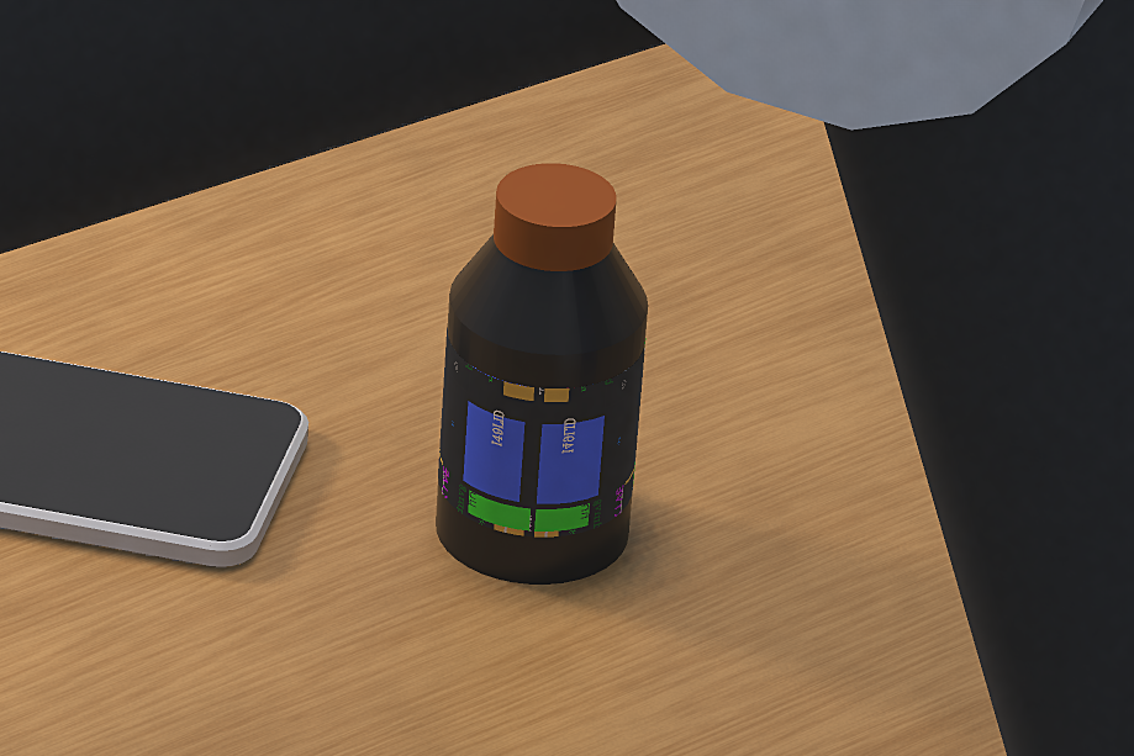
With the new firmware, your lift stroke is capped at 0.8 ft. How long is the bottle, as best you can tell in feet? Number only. 0.4
